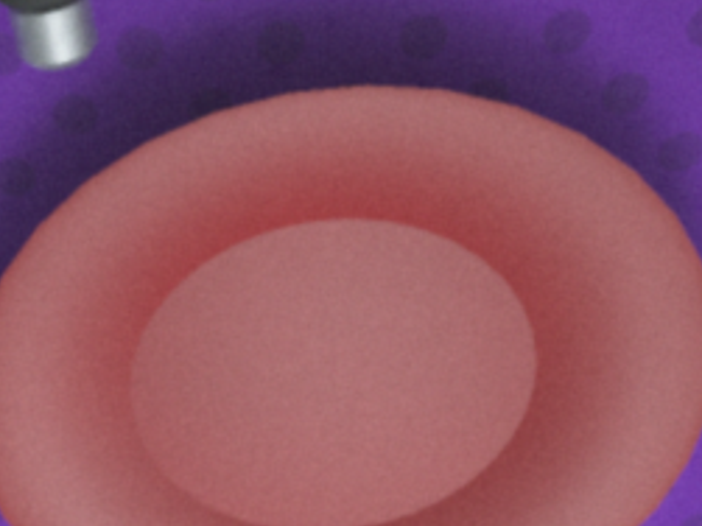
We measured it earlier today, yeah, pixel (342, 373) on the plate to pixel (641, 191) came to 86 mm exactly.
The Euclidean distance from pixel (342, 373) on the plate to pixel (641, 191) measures 86 mm.
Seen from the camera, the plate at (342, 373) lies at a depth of 335 mm.
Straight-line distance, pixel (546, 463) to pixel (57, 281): 143 mm.
